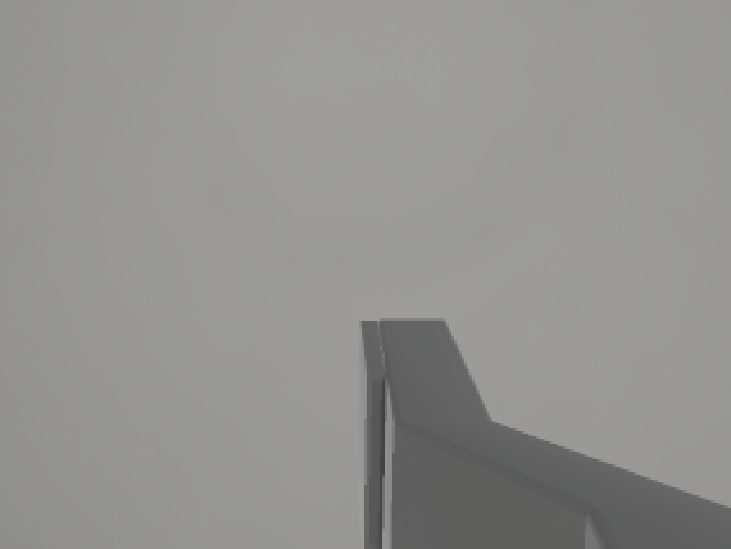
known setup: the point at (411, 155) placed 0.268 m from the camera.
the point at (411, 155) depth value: 0.268 m.
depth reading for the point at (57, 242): 0.252 m.
